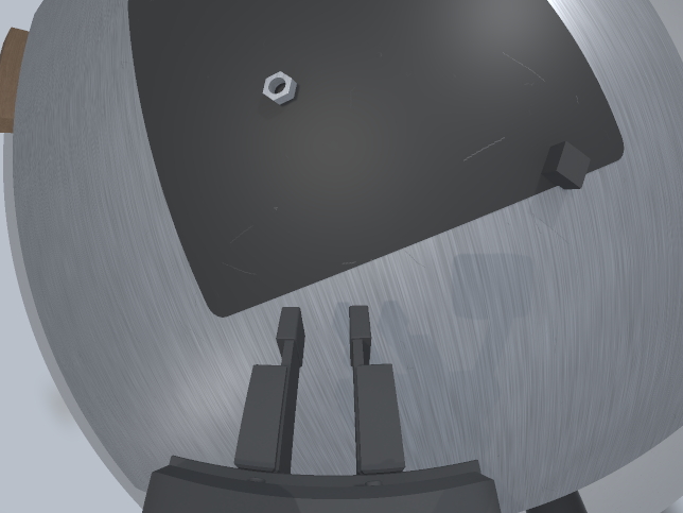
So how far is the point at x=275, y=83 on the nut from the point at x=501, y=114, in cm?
15.2 centimeters
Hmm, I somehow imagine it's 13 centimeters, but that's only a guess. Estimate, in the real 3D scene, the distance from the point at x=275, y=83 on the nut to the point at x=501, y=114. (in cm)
15.2 centimeters
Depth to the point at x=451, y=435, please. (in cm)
19.5 centimeters
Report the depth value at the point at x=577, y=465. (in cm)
17.4 centimeters
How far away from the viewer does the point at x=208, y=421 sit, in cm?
24.9 centimeters
